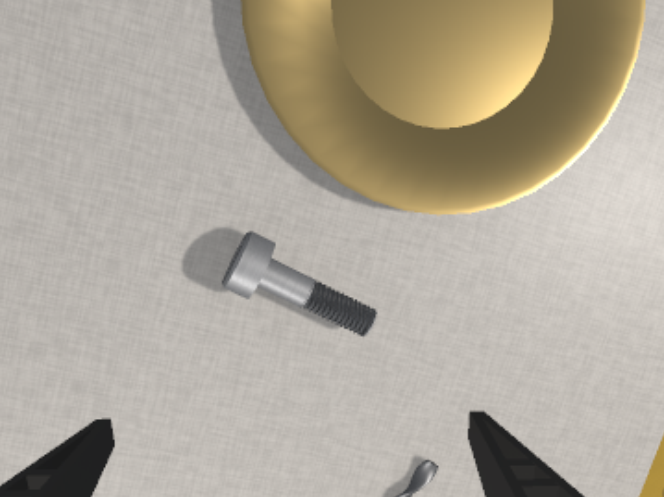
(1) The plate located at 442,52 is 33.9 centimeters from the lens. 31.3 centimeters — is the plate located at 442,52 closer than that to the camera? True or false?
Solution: False.
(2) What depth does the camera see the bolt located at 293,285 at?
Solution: Depth: 32.3 centimeters.
